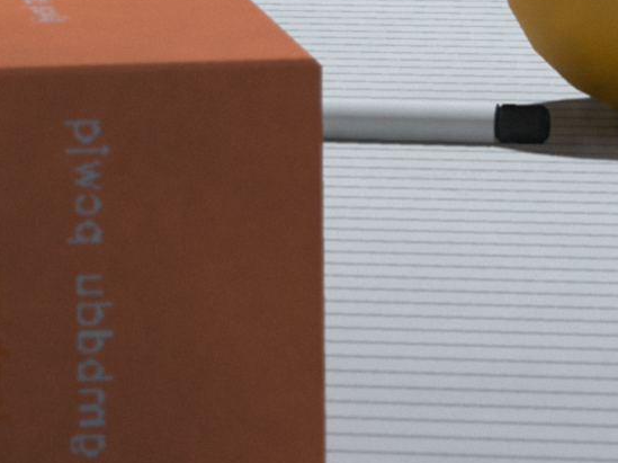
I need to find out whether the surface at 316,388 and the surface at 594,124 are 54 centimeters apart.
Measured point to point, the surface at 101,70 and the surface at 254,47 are 2 centimeters apart.
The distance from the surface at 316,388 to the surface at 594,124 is 39 centimeters.
